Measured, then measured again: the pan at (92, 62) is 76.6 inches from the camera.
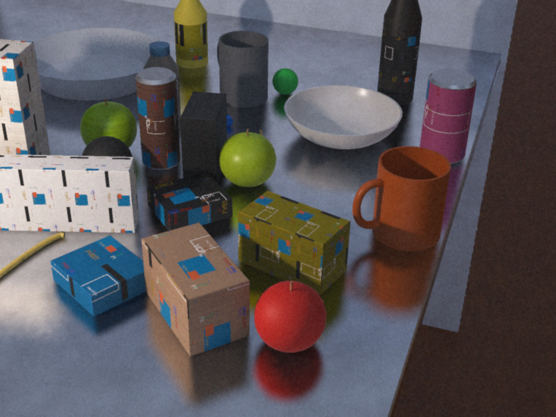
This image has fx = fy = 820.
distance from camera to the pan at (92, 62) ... 76.6 inches.
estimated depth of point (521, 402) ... 90.5 inches.
